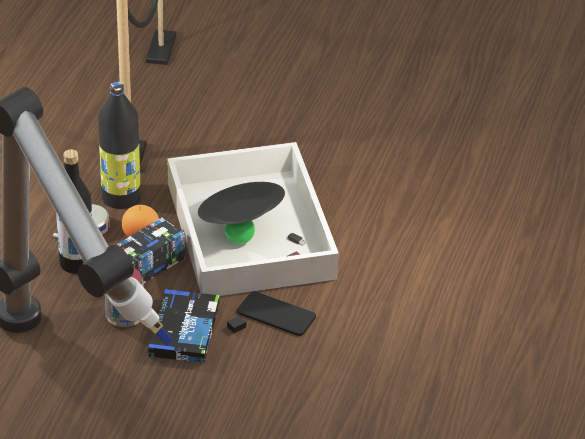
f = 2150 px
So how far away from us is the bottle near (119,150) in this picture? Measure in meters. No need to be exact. 4.8 m
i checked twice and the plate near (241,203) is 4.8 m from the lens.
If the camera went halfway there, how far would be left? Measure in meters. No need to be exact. 2.4 m
